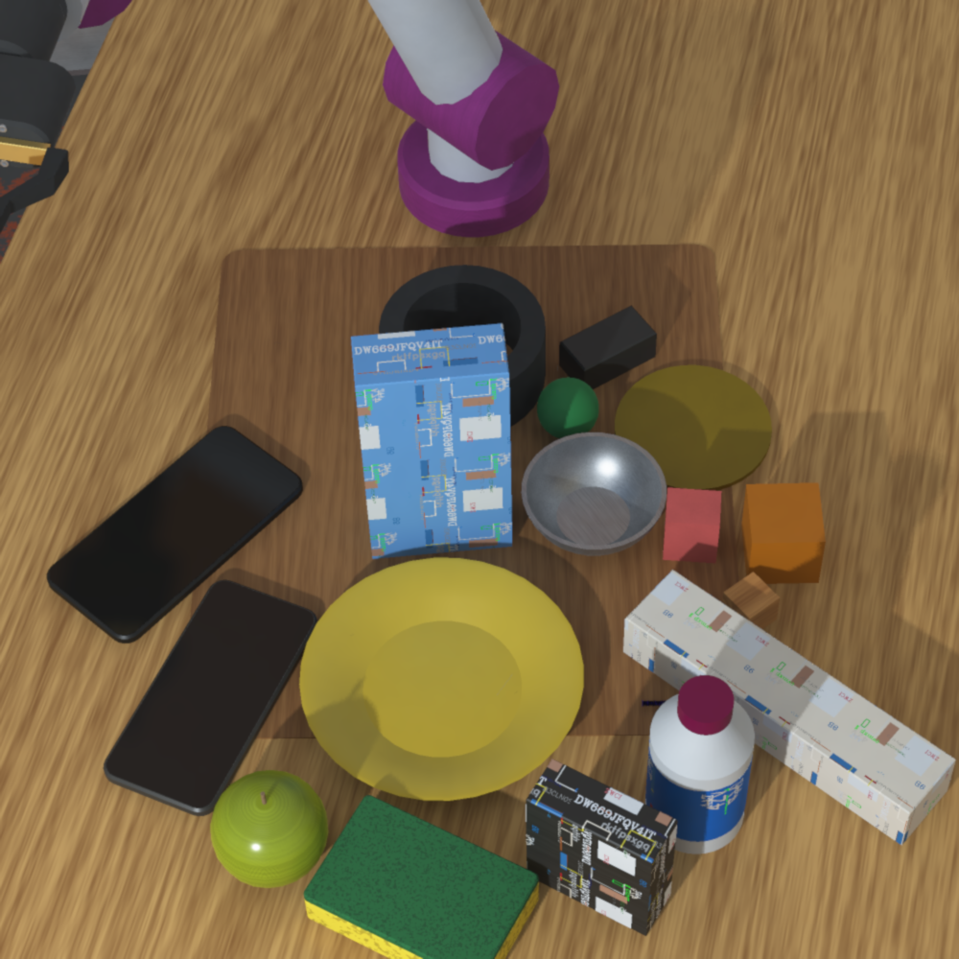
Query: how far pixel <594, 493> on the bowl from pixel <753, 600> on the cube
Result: Approx. 0.13 meters
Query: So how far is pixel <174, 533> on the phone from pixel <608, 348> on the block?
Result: Approx. 0.3 meters
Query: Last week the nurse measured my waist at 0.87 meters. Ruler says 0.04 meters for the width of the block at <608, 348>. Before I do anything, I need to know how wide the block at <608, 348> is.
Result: 0.04 meters
